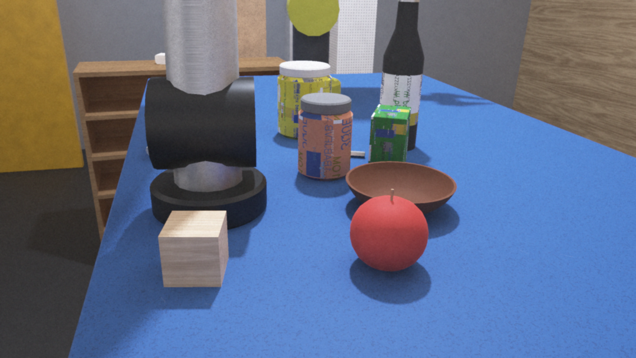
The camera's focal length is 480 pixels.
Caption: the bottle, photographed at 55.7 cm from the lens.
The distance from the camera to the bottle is 55.7 cm.
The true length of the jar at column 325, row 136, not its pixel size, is 9 cm.
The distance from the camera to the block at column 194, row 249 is 31.3 cm.
